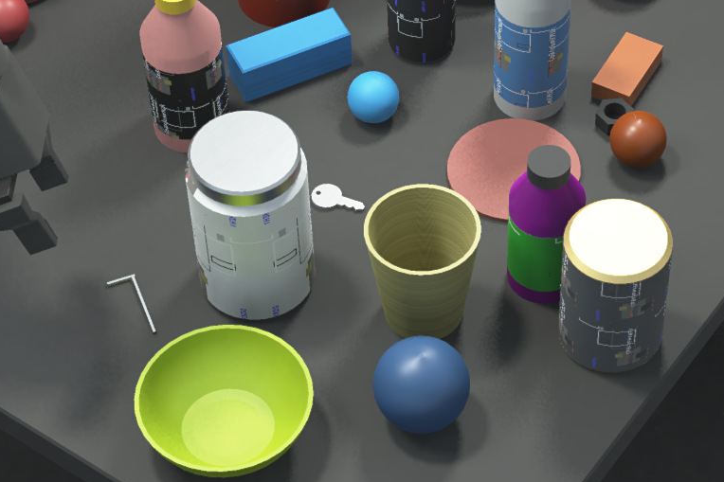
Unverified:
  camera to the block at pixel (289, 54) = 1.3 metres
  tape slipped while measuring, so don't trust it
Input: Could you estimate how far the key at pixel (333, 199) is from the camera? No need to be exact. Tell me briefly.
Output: 1.7 metres, roughly.
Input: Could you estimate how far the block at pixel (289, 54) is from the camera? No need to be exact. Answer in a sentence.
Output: I'd say 1.8 metres.
